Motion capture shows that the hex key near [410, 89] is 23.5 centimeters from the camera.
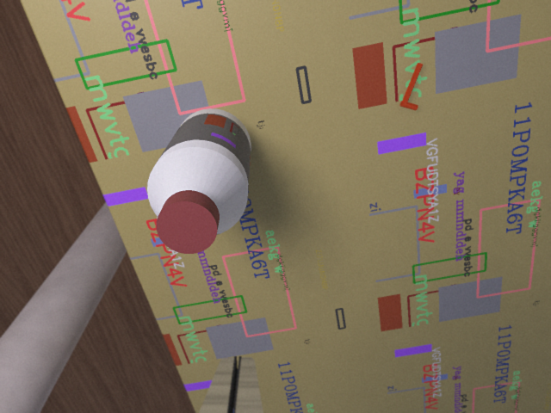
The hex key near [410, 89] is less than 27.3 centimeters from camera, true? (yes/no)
yes

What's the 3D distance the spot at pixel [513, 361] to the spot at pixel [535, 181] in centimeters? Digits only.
16.6

